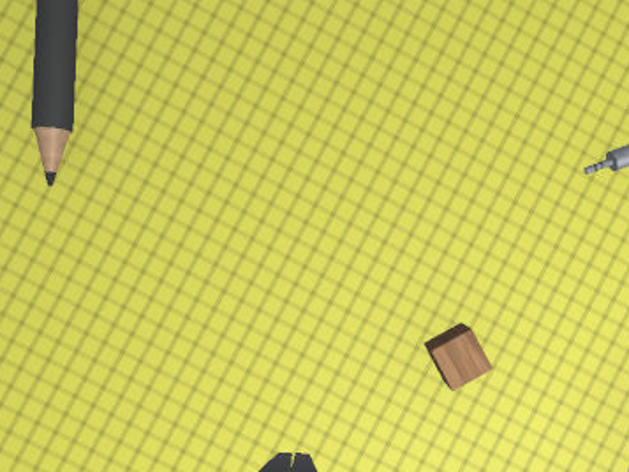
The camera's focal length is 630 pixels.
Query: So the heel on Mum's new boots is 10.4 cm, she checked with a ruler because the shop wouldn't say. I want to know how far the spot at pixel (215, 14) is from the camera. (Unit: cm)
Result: about 29.9cm
